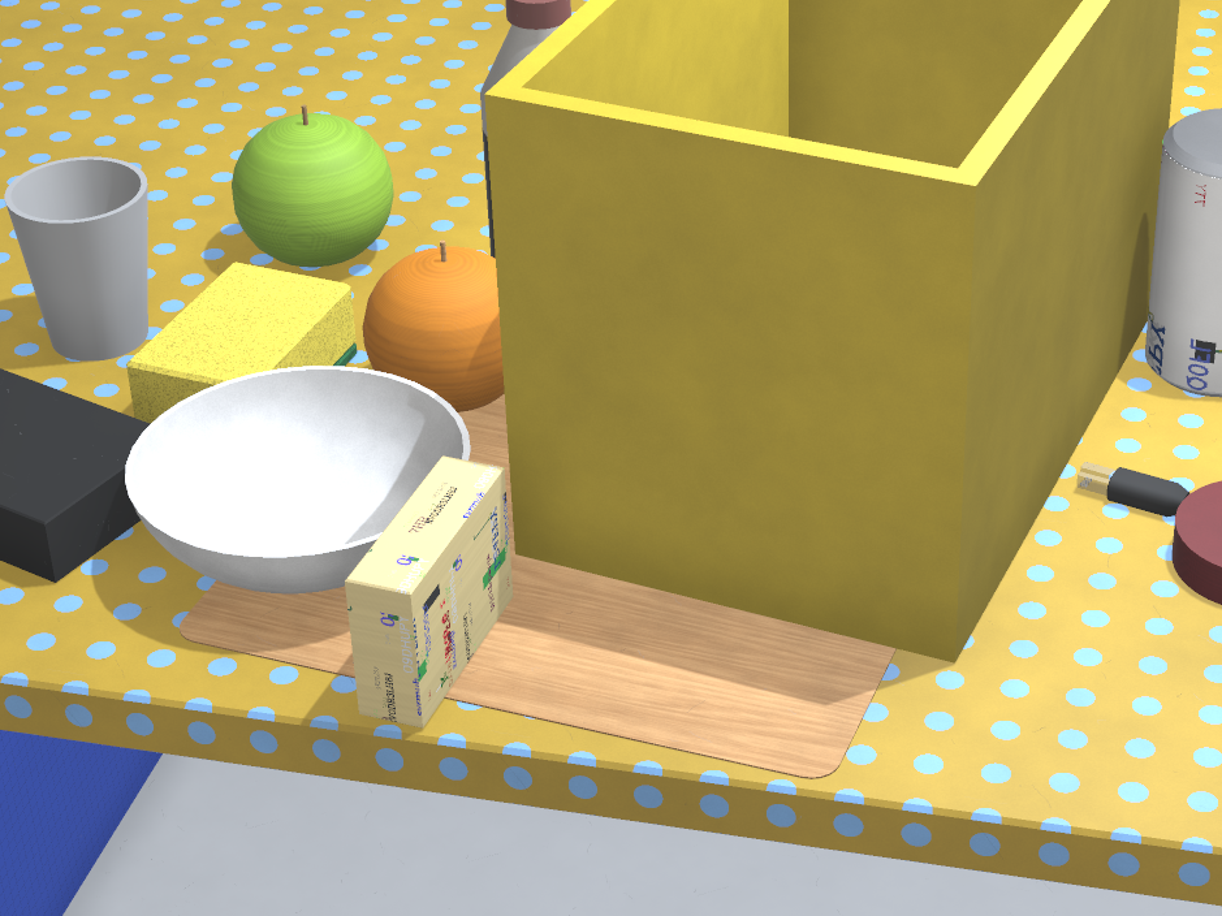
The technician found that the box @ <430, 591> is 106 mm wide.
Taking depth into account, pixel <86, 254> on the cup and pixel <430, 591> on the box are 316 mm apart.
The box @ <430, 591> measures 106 mm across.
